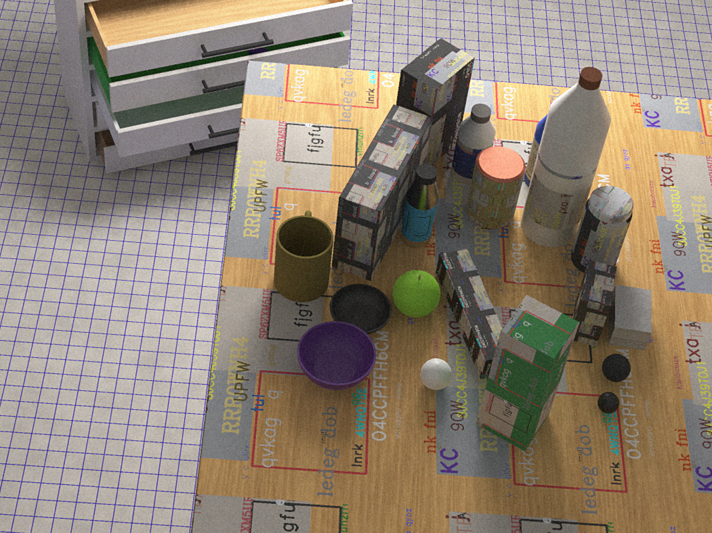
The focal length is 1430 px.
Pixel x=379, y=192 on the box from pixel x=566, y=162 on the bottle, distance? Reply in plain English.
Approximately 0.9 feet.
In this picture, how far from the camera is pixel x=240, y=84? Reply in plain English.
Looks like 10.2 feet.
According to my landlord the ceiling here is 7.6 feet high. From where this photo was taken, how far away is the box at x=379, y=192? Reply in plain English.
The depth is 6.5 feet.
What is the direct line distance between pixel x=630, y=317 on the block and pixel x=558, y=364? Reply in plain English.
Roughly 0.9 feet in a straight line.
